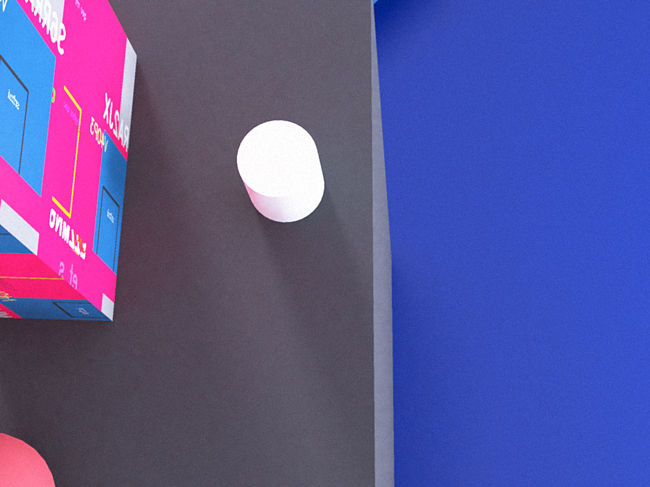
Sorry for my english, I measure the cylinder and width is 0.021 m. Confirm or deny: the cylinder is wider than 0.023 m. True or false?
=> False.
